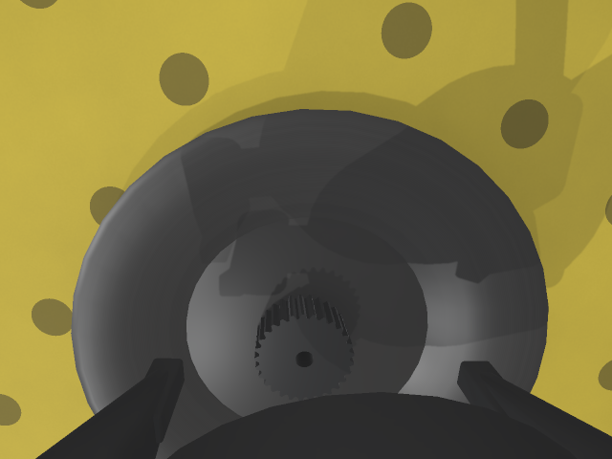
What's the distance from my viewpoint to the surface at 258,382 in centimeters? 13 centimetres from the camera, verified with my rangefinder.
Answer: That's 13 centimetres.
